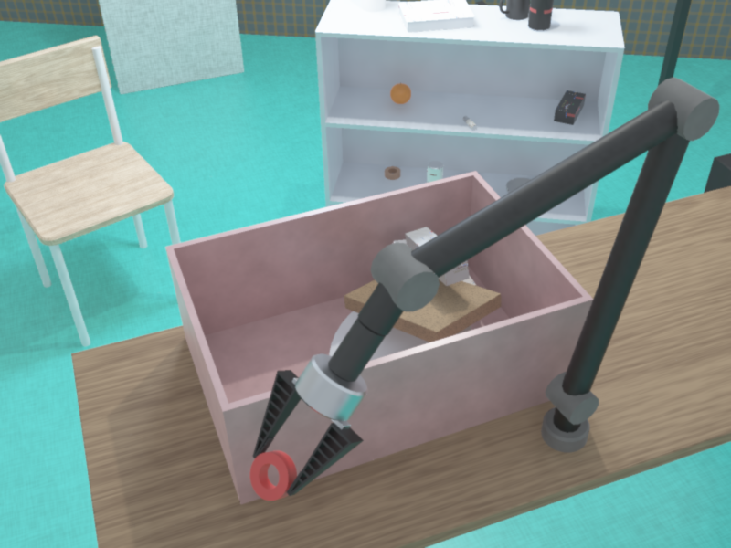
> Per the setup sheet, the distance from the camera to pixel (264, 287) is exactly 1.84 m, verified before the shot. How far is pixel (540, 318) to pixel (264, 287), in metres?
0.63 m
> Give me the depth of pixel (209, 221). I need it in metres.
3.93 m
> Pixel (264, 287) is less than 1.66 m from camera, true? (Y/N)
N
